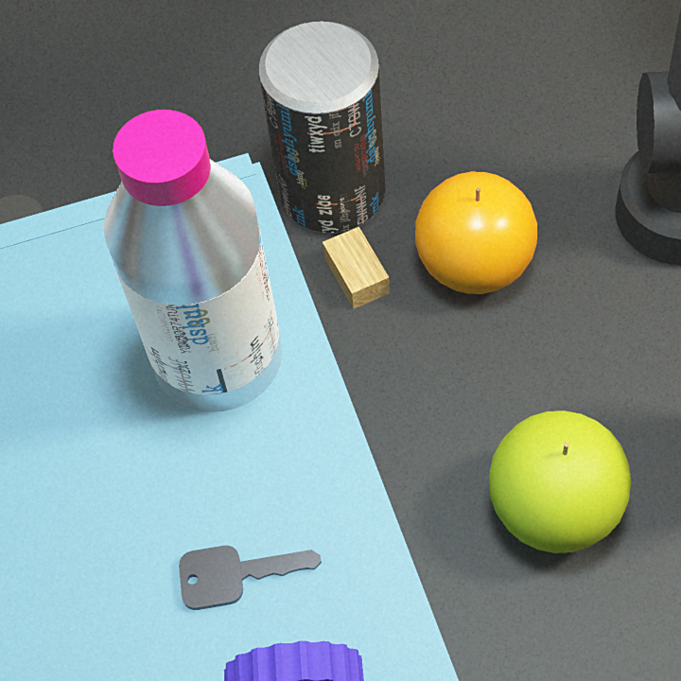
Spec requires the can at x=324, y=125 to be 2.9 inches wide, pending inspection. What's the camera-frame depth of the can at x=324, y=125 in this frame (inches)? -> approx. 29.5 inches
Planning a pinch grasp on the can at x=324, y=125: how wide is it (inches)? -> approx. 2.5 inches
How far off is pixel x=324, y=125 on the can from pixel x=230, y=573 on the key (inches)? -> approx. 12.2 inches
